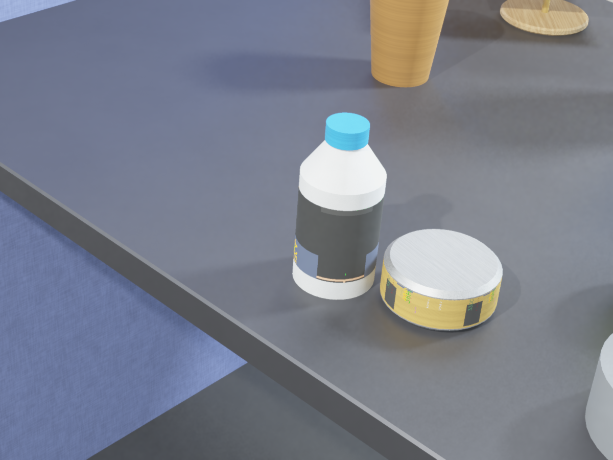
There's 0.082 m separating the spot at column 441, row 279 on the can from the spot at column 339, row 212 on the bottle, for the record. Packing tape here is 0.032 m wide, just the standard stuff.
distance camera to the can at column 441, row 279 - 0.775 m
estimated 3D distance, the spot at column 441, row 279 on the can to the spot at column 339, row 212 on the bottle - 0.082 m
